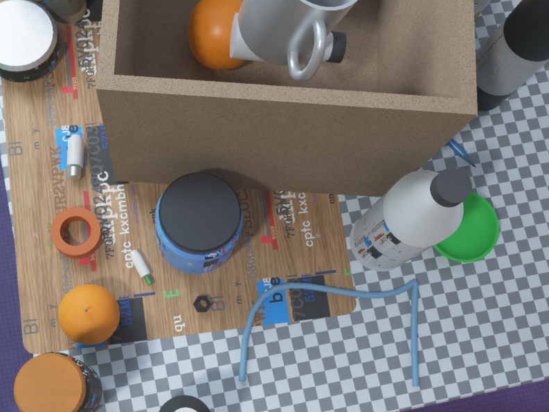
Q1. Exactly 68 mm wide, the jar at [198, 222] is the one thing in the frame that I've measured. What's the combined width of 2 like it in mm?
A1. 136 mm

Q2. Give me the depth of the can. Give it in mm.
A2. about 603 mm

